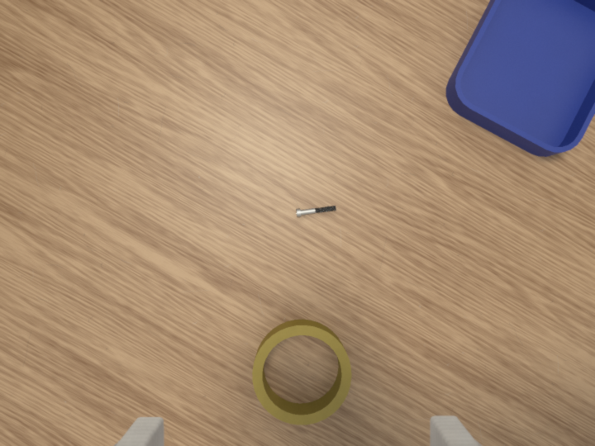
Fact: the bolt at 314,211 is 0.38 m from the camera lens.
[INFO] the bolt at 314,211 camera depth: 0.38 m
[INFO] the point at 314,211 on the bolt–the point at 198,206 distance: 0.117 m
